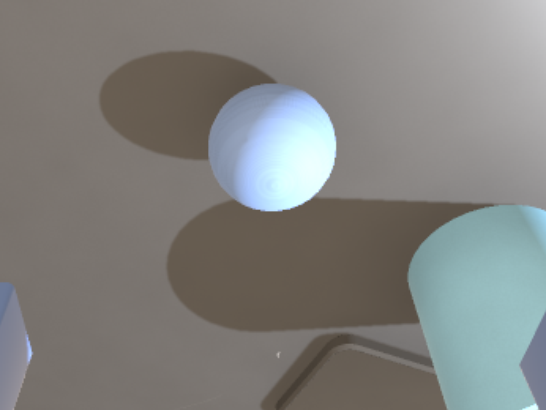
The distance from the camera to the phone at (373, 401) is 305 mm.
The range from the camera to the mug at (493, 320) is 208 mm.
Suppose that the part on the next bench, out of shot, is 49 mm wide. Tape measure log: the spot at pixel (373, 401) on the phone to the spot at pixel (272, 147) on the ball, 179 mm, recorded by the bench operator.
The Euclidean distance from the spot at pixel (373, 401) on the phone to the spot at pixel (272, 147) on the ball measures 179 mm.
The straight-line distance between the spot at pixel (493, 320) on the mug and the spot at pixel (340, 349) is 89 mm.
